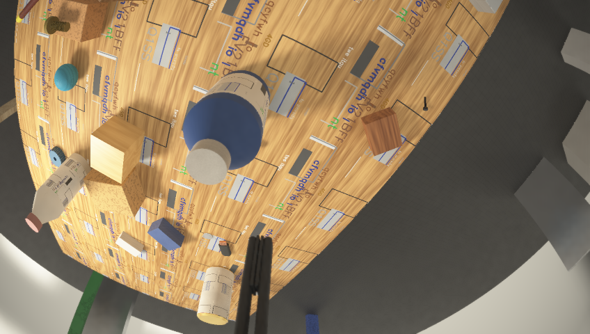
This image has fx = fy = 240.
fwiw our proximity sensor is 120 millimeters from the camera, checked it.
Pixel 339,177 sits 343 millimeters from the camera.
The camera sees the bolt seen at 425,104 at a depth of 272 millimeters.
